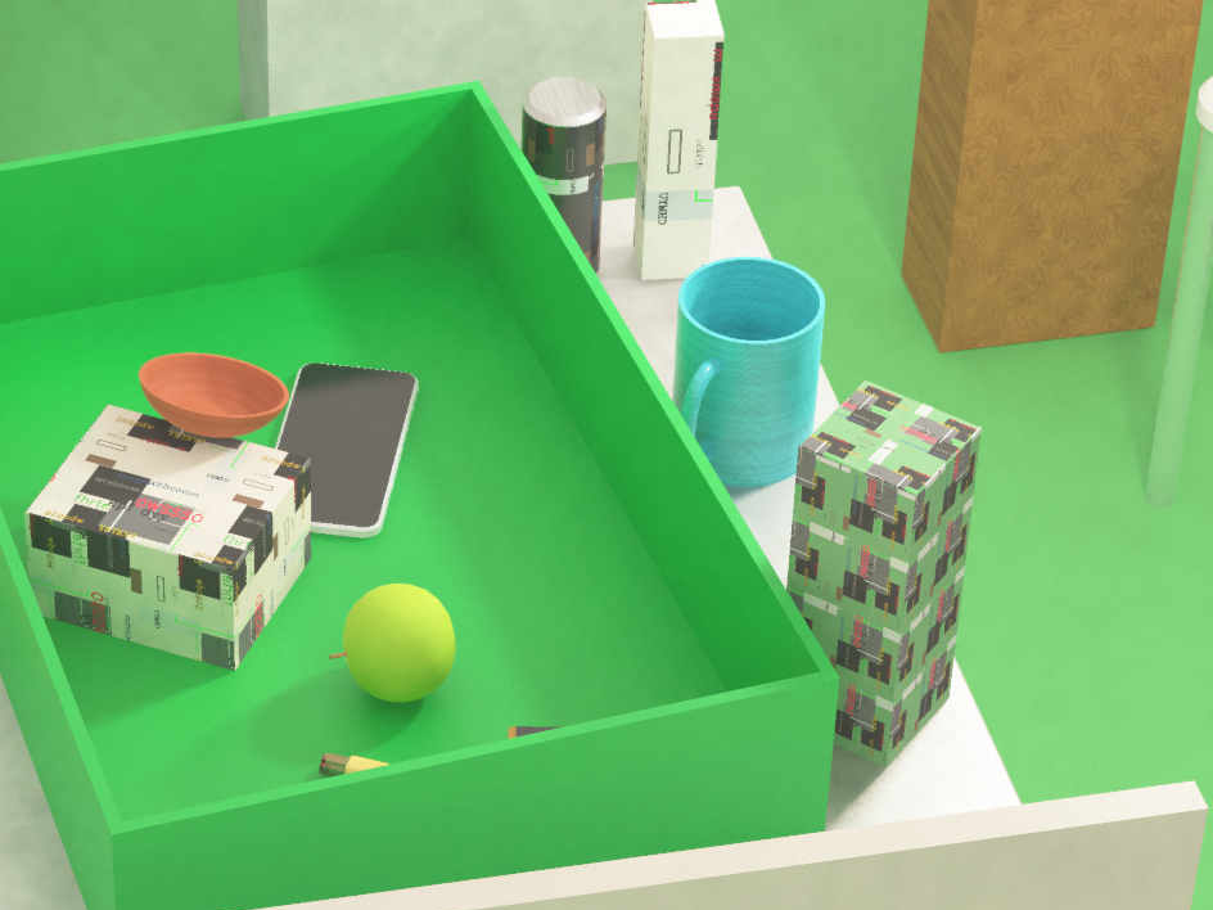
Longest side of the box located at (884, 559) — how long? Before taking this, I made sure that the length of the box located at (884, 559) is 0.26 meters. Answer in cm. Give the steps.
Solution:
Physical size ≈ 26.0 cm, as given
There's nothing to calculate: the length is 26.0 cm.
